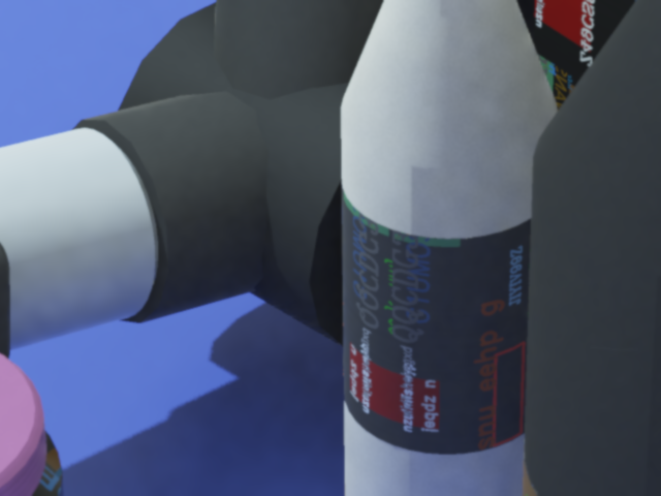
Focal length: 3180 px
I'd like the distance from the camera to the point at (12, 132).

44.7 inches

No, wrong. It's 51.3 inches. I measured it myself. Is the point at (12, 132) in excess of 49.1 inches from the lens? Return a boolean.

true

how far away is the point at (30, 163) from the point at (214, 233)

2.6 inches

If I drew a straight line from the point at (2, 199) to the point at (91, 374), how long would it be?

5.9 inches

